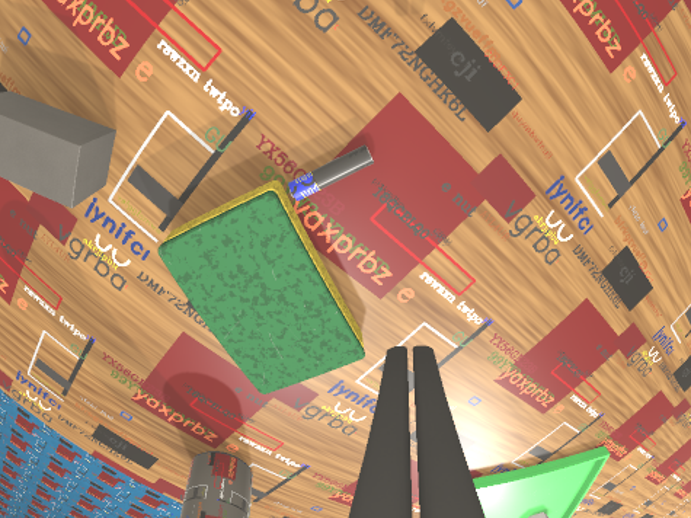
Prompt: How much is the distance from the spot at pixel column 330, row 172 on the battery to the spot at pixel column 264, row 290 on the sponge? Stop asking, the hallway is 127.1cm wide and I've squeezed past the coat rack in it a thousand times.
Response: 7cm

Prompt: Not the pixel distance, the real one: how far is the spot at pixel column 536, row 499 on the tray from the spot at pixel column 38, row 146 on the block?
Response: 53.3cm

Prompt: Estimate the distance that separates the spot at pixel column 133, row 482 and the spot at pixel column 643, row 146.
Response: 217.3cm

